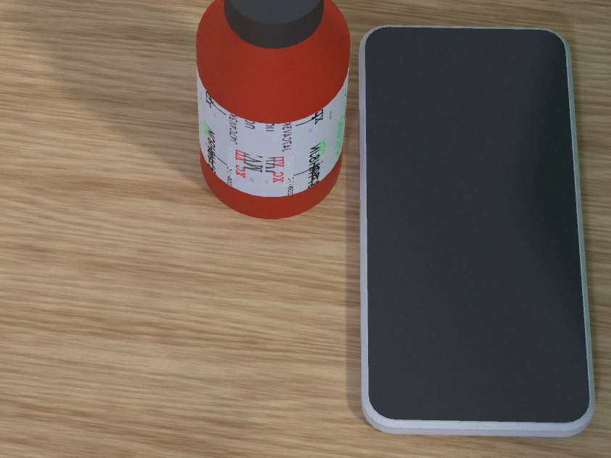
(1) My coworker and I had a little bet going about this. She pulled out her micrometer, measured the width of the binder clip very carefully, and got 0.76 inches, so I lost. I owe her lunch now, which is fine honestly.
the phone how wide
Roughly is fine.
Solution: Width-wise, the phone comes in at 3 inches.
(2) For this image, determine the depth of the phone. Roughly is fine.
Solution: Relative to the camera, the phone sits at a depth of 27 inches.
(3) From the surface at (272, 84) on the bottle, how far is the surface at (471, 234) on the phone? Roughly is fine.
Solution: Taking depth into account, the surface at (272, 84) on the bottle and the surface at (471, 234) on the phone are 4 inches apart.
